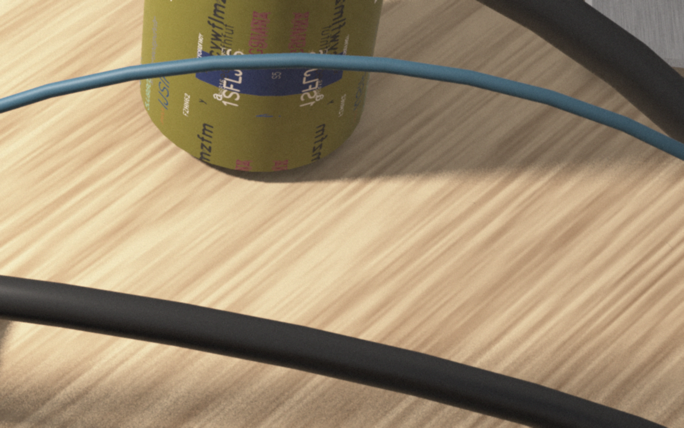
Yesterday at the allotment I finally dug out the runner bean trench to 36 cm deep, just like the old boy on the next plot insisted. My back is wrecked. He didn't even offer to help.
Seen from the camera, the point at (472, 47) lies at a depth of 74.2 cm.
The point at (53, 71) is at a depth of 71.1 cm.
